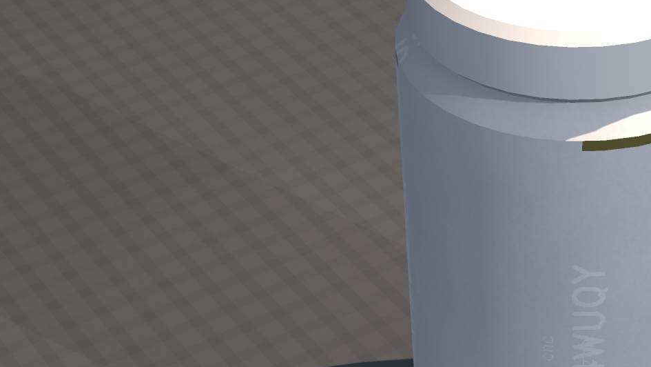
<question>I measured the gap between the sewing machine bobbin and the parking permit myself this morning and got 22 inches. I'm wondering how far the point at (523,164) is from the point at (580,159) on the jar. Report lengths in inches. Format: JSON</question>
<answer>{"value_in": 0.4}</answer>
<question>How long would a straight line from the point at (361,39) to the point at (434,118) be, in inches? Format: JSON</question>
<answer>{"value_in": 8.9}</answer>
